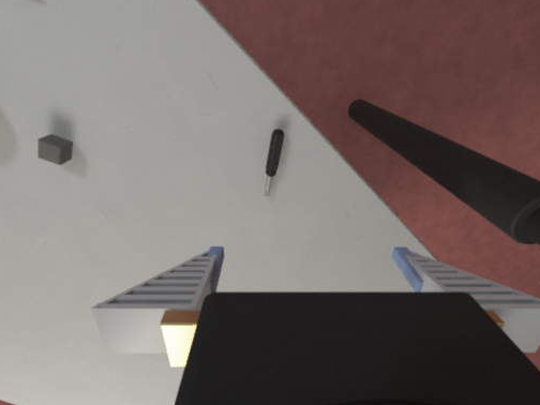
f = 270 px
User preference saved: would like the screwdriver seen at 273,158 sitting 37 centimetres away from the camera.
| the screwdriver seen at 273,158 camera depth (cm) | 33.9 |
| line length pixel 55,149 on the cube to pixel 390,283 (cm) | 53.6 |
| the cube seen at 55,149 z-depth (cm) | 31.8 |
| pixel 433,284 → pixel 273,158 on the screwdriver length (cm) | 25.3 |
